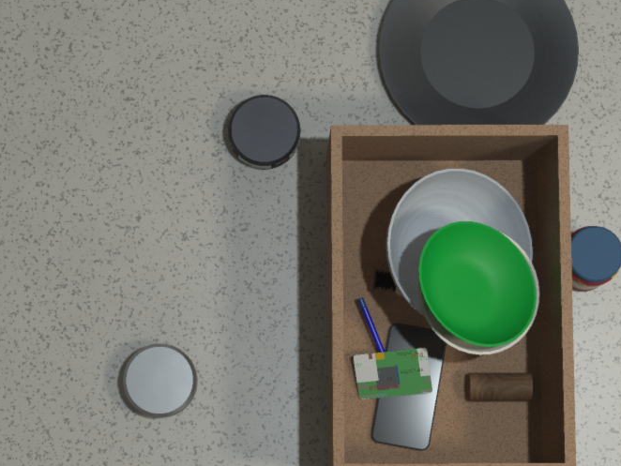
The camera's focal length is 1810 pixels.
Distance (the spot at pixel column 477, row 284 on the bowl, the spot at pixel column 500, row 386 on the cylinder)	0.14 meters
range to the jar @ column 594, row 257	2.04 meters
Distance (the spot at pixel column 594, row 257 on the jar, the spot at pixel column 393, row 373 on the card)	0.27 meters
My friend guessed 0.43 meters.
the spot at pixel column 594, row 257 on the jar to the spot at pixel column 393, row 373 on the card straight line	0.27 meters
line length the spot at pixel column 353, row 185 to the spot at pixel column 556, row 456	0.4 meters
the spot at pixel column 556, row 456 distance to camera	2 meters
